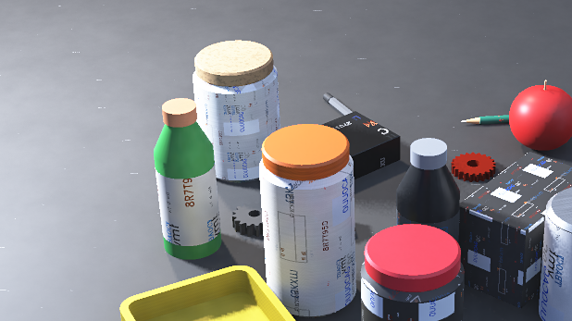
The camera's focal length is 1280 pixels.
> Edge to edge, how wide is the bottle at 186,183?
around 5.2 centimeters
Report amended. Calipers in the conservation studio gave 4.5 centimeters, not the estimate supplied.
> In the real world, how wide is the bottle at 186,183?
4.5 centimeters
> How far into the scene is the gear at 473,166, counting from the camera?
around 110.1 centimeters
